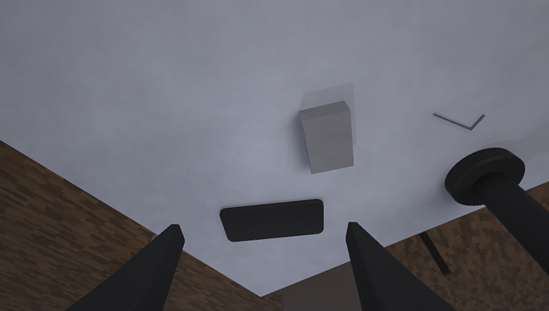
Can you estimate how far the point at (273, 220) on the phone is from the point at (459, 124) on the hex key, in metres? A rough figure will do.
0.27 metres
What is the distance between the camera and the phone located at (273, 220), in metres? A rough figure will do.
0.38 metres
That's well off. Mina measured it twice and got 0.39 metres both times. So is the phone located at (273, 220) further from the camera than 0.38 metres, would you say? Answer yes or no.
Yes
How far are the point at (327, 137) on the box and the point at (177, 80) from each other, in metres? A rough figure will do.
0.17 metres
